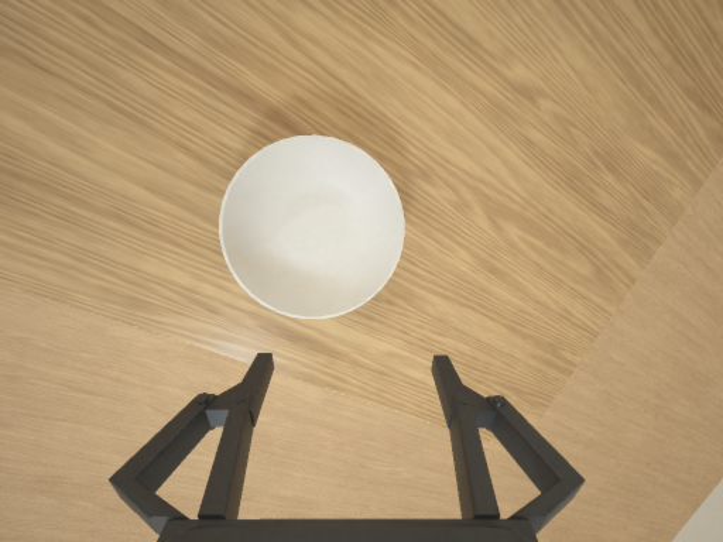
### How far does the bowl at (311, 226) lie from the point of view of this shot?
Roughly 33.7 cm

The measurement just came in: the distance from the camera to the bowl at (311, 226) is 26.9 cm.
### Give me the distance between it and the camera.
26.9 cm

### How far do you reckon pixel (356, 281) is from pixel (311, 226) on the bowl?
Roughly 6.6 cm

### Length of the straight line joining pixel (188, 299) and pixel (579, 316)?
Roughly 46 cm

